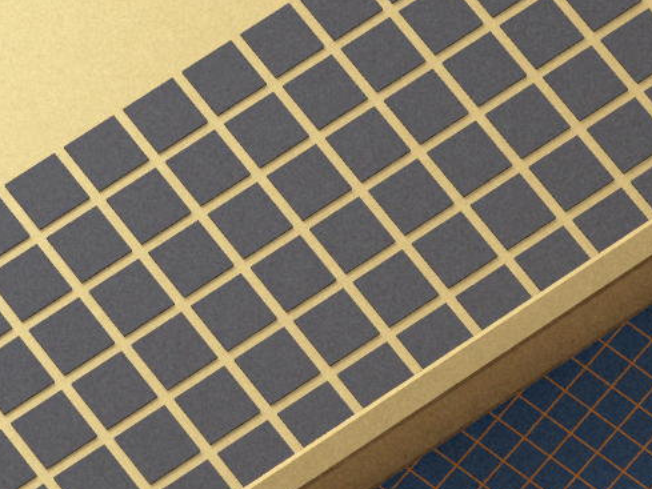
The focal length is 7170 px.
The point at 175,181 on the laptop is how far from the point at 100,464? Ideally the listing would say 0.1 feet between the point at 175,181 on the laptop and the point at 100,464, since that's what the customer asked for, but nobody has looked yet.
Somewhere around 0.3 feet.
